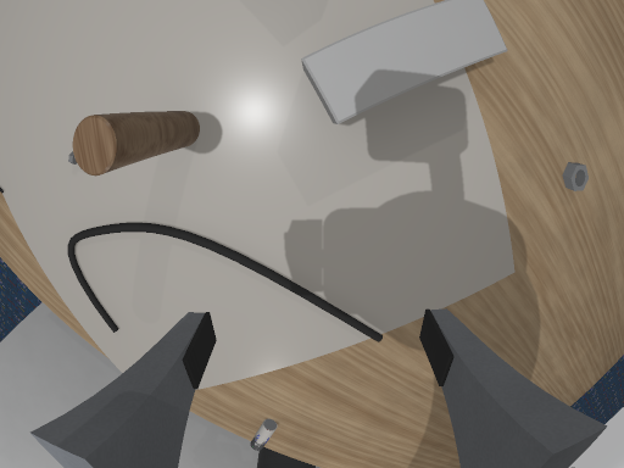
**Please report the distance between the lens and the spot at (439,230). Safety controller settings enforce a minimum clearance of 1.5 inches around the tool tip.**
7.2 inches

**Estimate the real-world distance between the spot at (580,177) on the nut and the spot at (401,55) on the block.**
6.7 inches

